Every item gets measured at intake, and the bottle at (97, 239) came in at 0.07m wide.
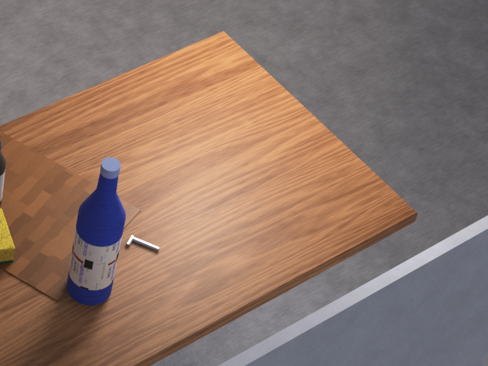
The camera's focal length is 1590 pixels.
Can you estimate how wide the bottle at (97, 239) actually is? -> 0.07m wide.
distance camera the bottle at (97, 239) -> Depth: 2.39m.
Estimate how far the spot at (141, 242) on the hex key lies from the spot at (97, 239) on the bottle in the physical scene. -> Straight line: 0.23m.
